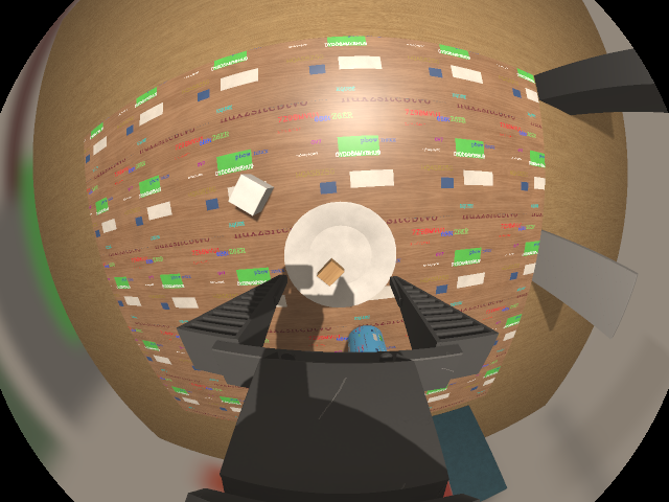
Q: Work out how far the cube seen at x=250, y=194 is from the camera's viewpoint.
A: 12.2 inches
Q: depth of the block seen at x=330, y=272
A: 15 inches
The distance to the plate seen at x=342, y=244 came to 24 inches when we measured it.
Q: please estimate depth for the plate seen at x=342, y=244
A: 24 inches
